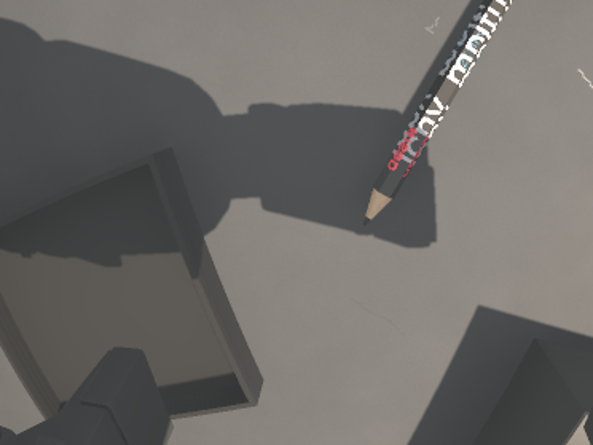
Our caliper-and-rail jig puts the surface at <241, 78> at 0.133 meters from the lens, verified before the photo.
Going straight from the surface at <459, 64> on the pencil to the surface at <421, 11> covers 0.021 meters.
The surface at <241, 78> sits 0.133 meters from the camera.
